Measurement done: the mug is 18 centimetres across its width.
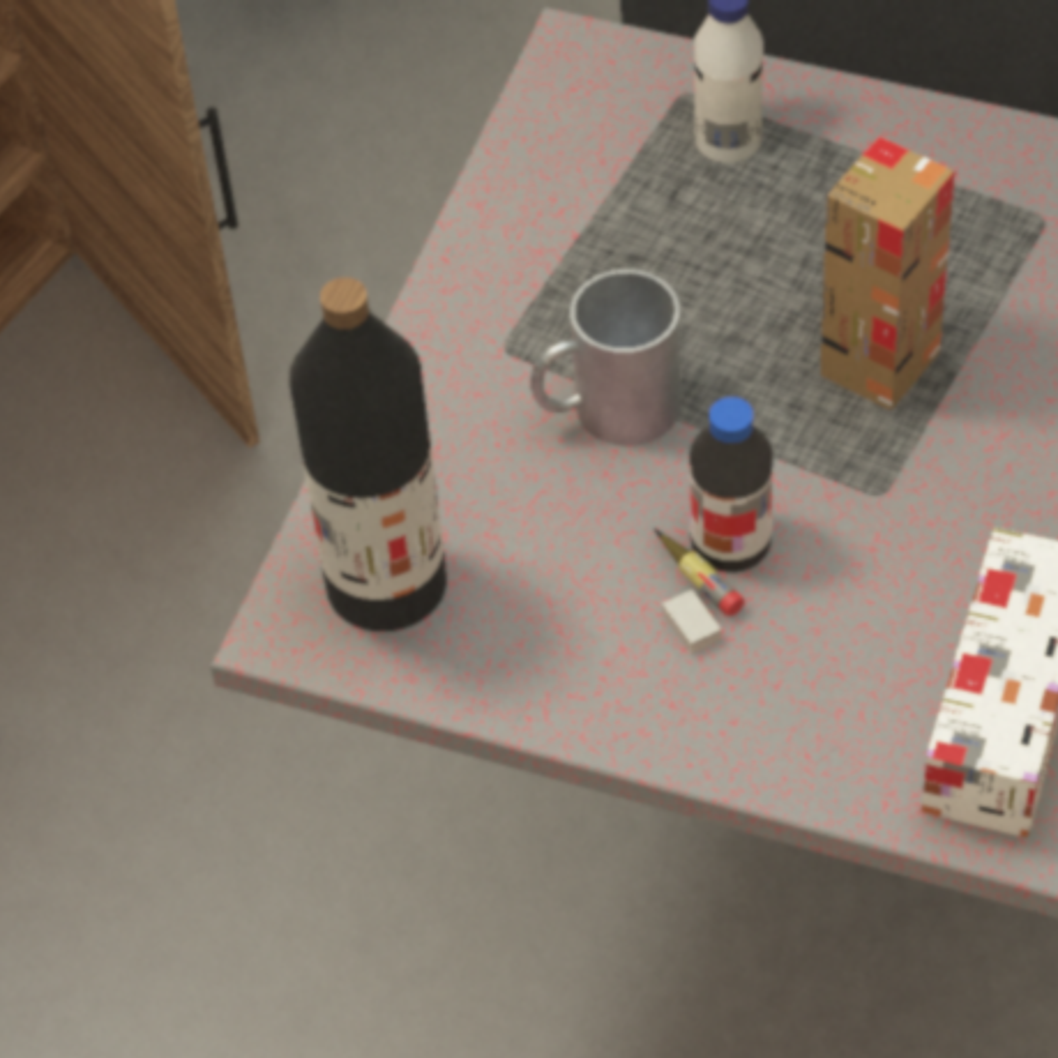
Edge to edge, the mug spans 18 centimetres.
